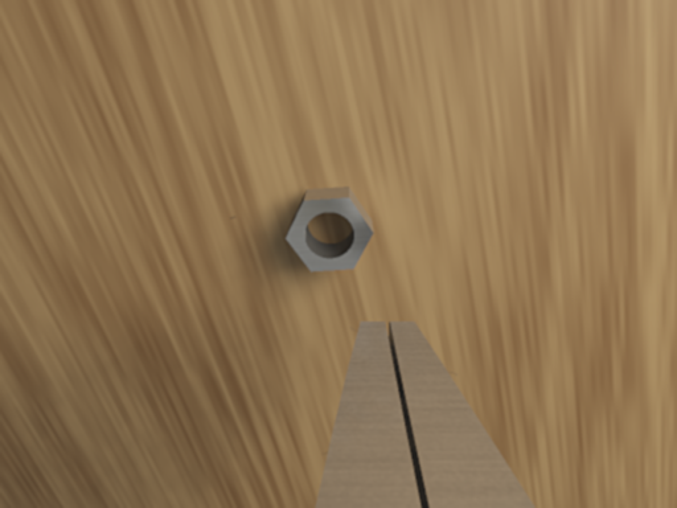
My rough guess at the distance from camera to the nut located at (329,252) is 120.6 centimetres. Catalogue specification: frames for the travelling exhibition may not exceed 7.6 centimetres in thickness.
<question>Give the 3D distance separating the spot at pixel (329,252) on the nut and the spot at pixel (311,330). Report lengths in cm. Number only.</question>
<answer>2.9</answer>
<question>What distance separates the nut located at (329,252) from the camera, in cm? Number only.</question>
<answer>13.4</answer>
